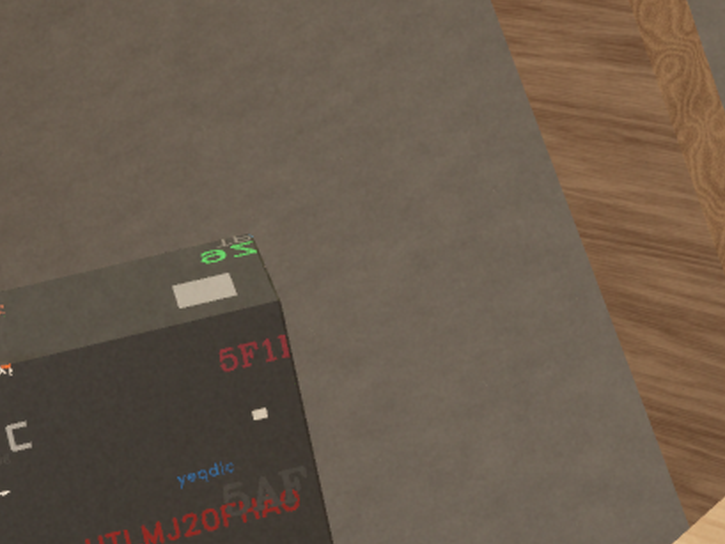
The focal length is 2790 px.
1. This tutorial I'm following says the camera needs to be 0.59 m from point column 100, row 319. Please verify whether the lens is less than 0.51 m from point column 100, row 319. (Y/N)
N
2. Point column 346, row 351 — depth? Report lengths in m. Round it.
3.15 m
